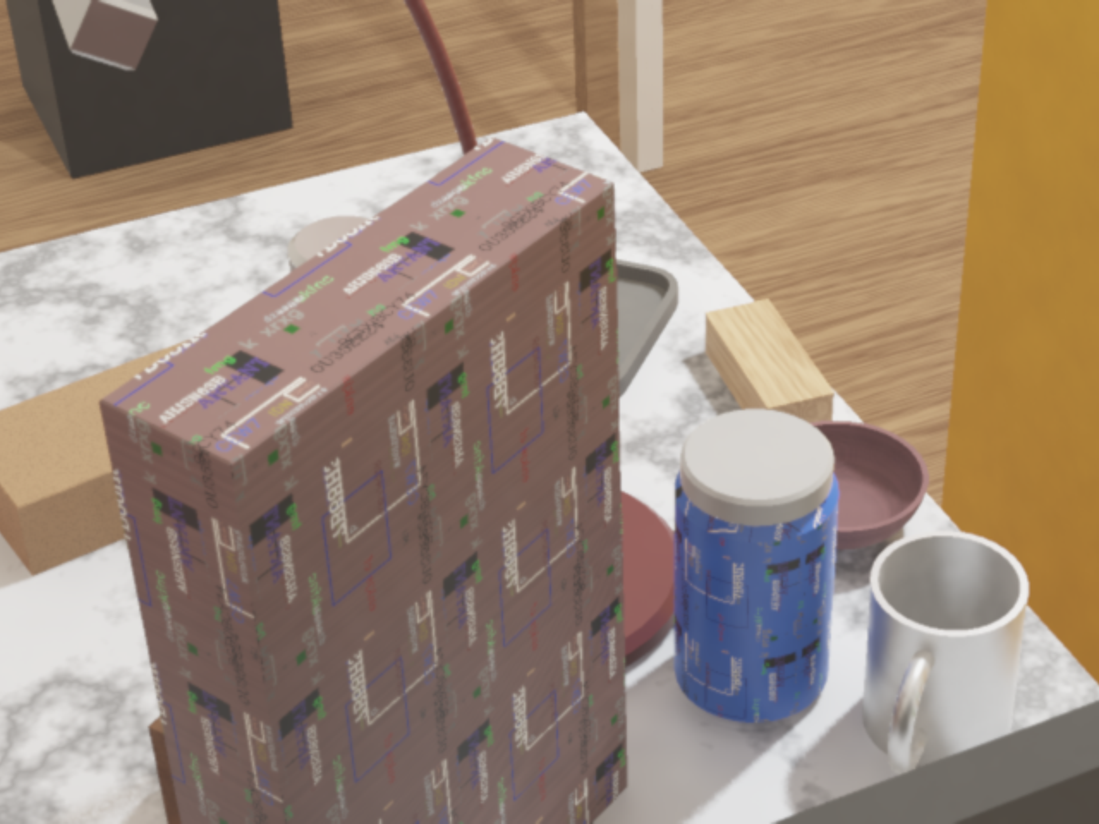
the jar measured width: 70 millimeters
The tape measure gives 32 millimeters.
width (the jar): 32 millimeters
